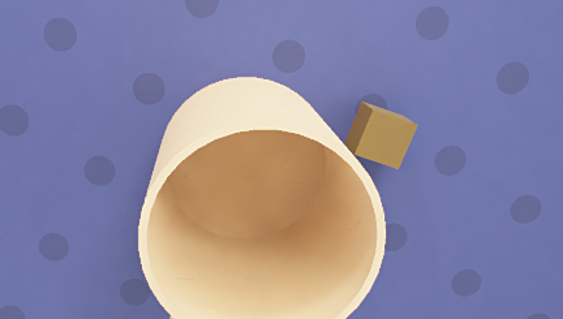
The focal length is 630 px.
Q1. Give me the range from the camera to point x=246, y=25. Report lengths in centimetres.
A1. 31.5

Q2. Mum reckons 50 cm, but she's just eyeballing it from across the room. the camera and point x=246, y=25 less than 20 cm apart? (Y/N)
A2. N

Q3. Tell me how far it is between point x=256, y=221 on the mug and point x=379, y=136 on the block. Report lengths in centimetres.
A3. 7.9

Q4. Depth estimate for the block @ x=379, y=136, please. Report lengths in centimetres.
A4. 31.3

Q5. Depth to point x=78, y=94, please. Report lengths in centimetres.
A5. 31.4

